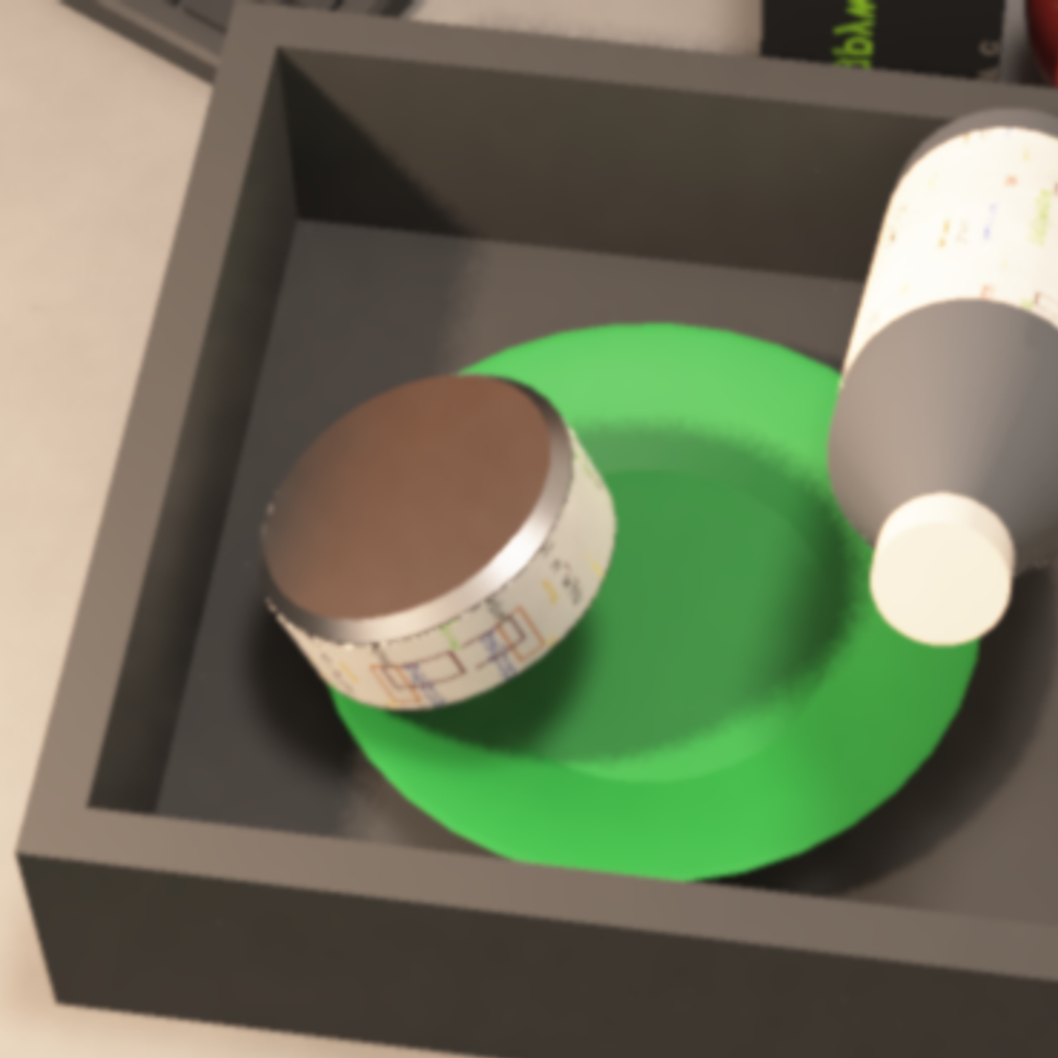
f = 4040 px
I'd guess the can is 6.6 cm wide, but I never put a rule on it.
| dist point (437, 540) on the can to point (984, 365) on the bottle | 14.6 cm |
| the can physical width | 8.2 cm |
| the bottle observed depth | 90.9 cm |
